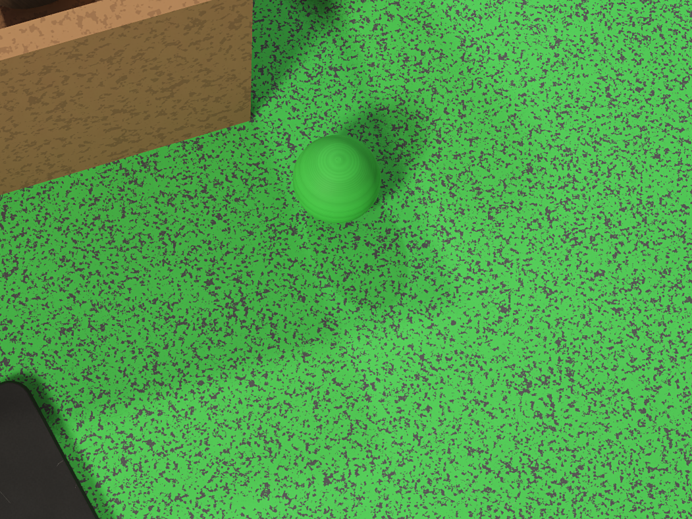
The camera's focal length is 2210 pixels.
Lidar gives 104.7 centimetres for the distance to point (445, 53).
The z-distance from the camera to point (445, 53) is 104.7 centimetres.
